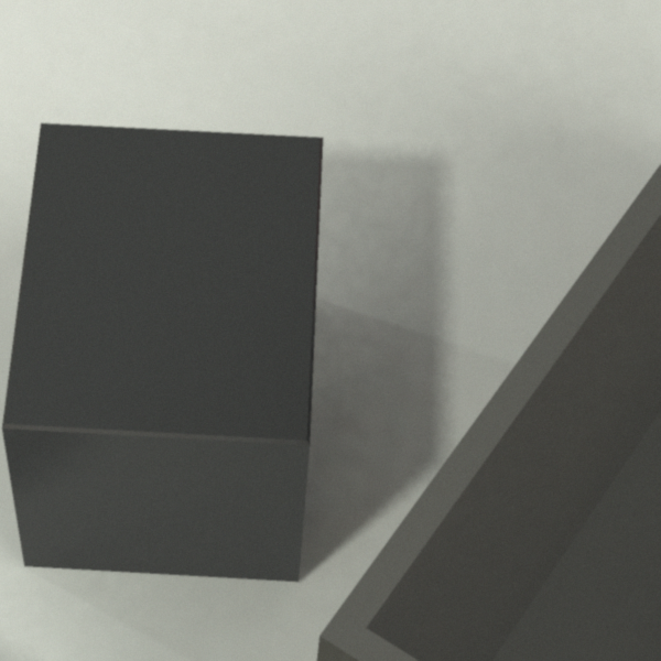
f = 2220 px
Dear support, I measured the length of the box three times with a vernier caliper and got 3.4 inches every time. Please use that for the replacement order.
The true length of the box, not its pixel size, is 3.4 inches.
